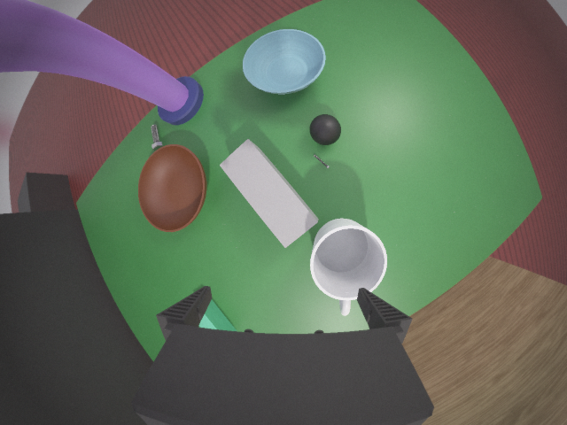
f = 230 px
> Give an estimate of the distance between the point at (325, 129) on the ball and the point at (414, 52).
24 centimeters
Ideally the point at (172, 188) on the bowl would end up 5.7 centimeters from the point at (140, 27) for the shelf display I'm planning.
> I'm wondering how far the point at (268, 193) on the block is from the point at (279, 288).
15 centimeters
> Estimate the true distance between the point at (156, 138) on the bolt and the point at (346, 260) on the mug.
37.3 centimeters
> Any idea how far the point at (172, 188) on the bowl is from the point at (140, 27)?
212.7 centimeters
